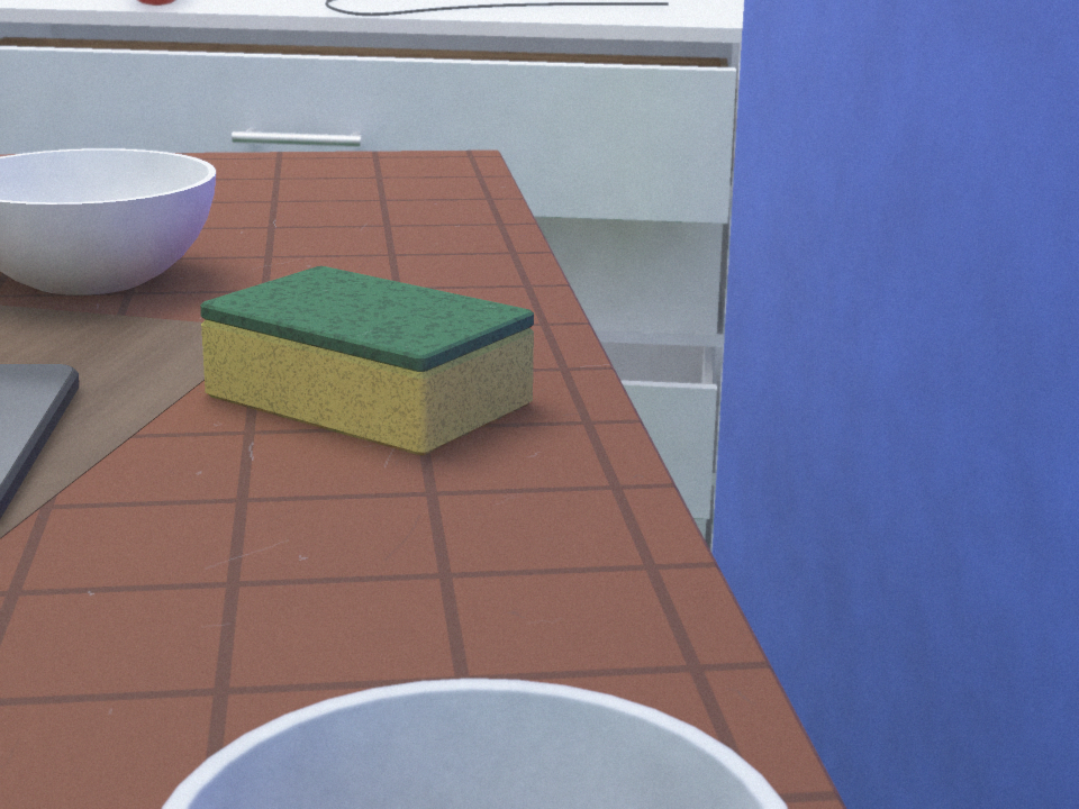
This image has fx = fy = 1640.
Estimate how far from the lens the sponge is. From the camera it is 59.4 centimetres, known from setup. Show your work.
Depth = 59.4 cm, as given
There's nothing to calculate: the depth is 59.4 cm.
